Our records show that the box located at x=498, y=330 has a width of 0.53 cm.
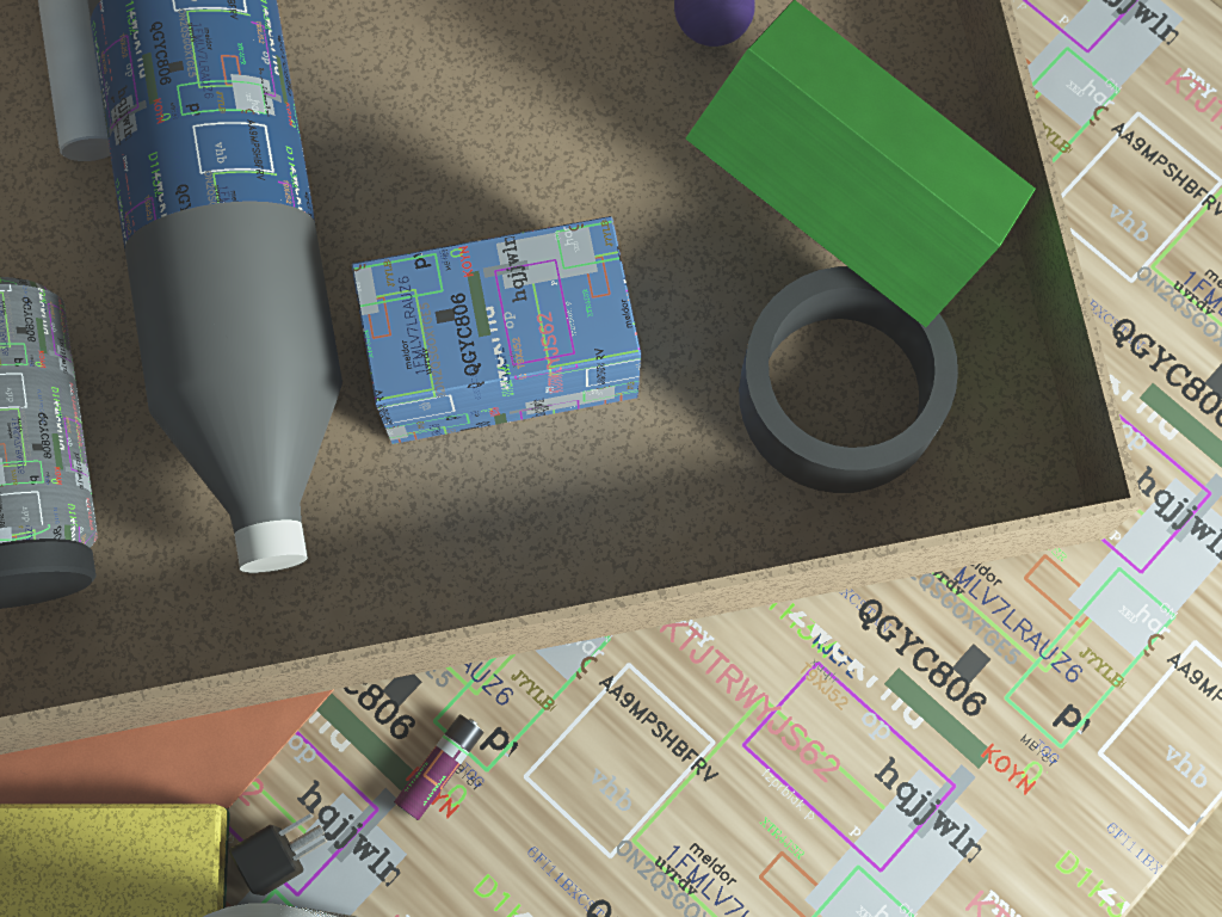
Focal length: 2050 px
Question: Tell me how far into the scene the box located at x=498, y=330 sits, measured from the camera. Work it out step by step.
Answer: 0.53 cm can't be right, so I'll go by the picture.
True size: about 11.9 cm
Edges: (368, 354), (630, 306)
Apparent size = sqrt((630 - 368)^2 + (354 - 306)^2) = 266 px
Distance = focal length * true size / apparent size = 2050 * 11.9 / 266 = 91.7 cm
